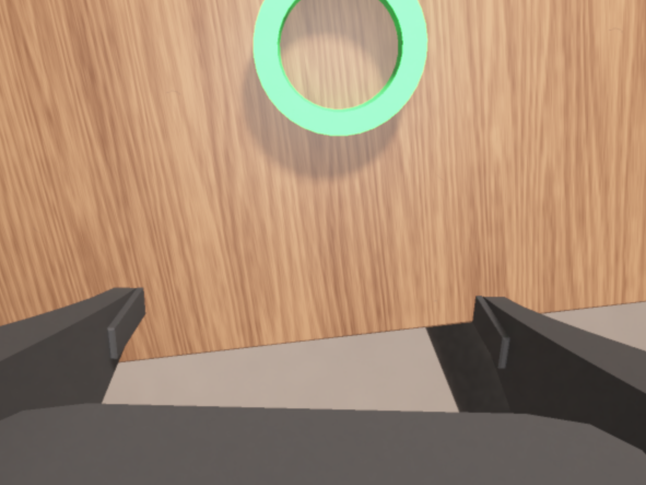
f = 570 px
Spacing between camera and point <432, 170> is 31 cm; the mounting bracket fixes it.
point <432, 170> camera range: 31 cm
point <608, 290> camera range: 33 cm
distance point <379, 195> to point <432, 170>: 3 cm
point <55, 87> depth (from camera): 30 cm
